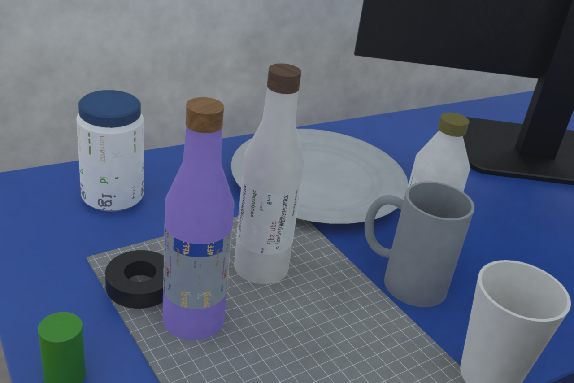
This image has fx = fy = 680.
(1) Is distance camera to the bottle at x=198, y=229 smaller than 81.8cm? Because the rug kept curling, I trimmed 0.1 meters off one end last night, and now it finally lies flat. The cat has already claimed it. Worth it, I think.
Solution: Yes.
